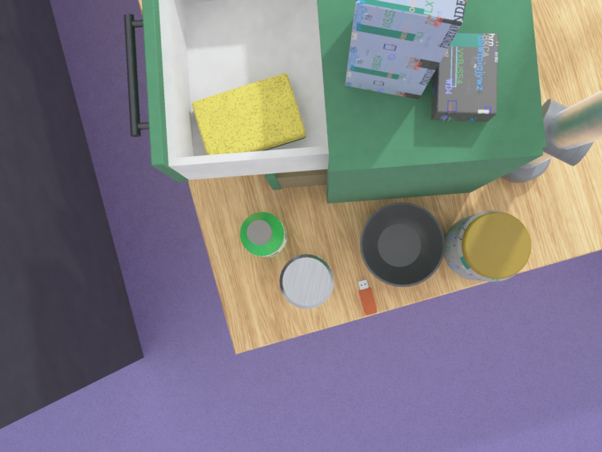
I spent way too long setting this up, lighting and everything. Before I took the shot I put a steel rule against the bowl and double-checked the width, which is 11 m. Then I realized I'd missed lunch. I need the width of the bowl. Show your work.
11 m can't be right, so I'll go by the picture.
Depth ≈ 87.3 cm
Endpoints: (372, 274), (432, 215)
Size in pixels = √((432 - 372)² + (274 - 215)²) = 84 px
Focal length ≈ 650 px
True size = depth · size in pixels / focal length = 87.3 · 84 / 650 = 11.3 cm
